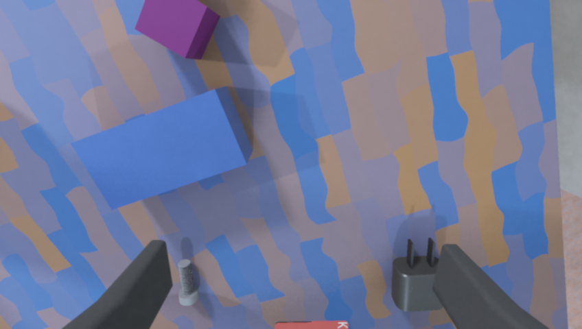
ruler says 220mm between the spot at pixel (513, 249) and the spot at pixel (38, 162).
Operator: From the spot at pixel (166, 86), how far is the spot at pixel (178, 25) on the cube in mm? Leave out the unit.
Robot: 30
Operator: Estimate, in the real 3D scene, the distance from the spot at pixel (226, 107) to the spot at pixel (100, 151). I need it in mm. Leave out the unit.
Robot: 48
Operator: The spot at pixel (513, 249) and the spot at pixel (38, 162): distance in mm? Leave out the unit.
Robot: 220
